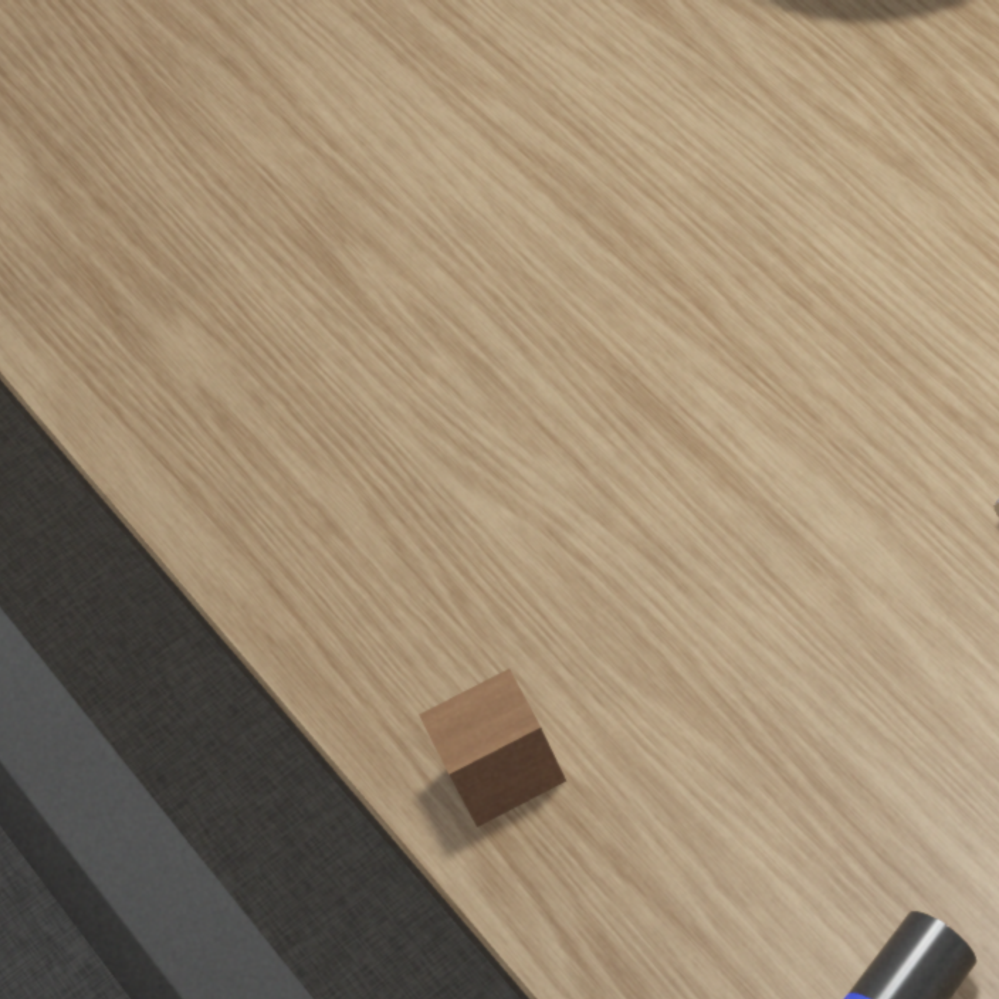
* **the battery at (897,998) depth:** 1.31 m
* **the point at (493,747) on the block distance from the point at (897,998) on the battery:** 0.21 m
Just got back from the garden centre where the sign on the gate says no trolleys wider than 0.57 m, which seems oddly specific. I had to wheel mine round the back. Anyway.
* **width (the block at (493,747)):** 0.04 m
